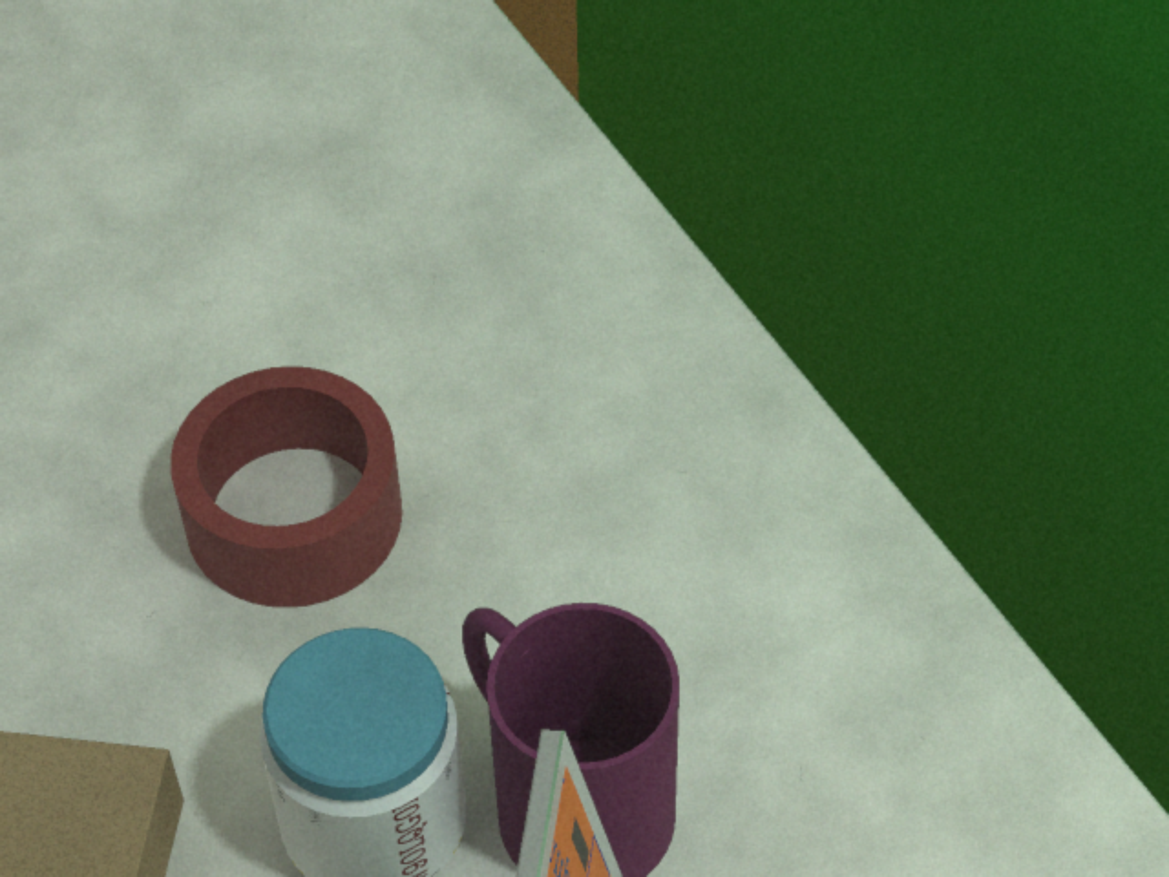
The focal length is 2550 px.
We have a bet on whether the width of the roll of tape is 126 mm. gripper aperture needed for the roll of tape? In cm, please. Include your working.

Depth: about 112.3 cm
Endpoints: (182, 513), (395, 460)
Size in the image = sqrt((395 - 182)^2 + (513 - 460)^2) = 219 px
True size = depth * size in the image / focal length = 112.3 * 219 / 2550 = 9.6 cm
